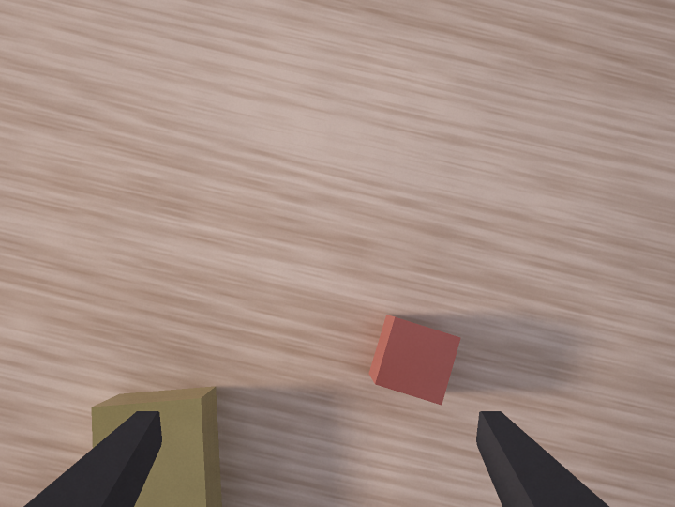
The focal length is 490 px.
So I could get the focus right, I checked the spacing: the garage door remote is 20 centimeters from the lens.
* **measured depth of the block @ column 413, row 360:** 21.5 centimeters
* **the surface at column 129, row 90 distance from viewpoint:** 25.4 centimeters
